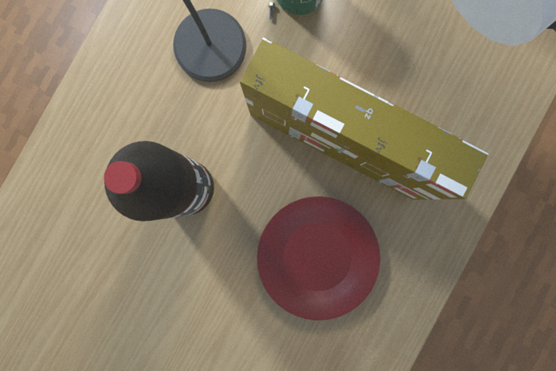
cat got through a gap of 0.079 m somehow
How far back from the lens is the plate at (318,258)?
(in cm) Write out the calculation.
True span: about 18.8 cm
Opposite edges: (257, 258), (380, 258)
Apparent span = 380 - 257 = 123 px
Focal length: about 470 px
Distance = focal length * true span / apparent span = 470 * 18.8 / 123 = 71.8 cm
